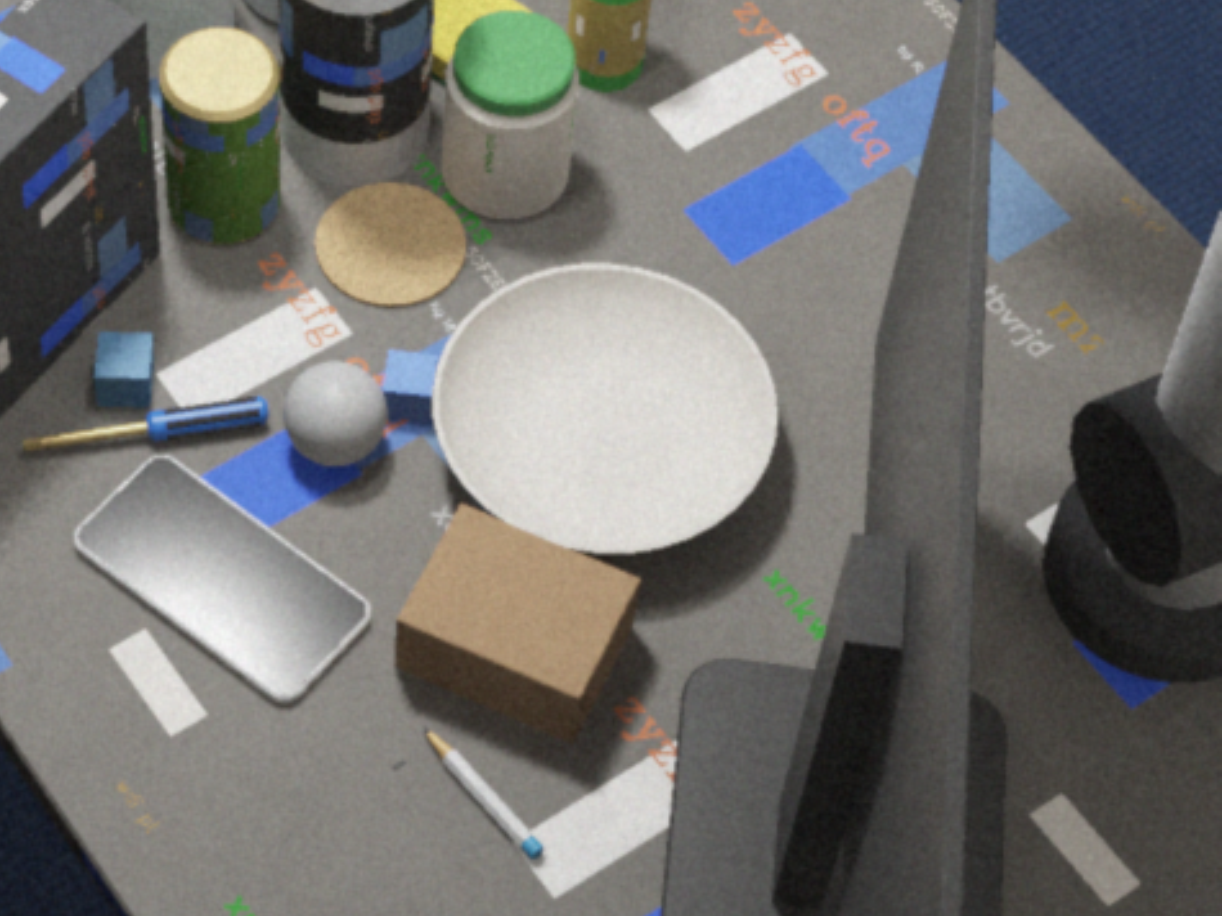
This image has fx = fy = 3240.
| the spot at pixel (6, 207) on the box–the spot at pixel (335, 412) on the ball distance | 0.21 metres |
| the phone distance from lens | 1.73 metres |
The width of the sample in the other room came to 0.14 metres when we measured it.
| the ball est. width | 0.05 metres |
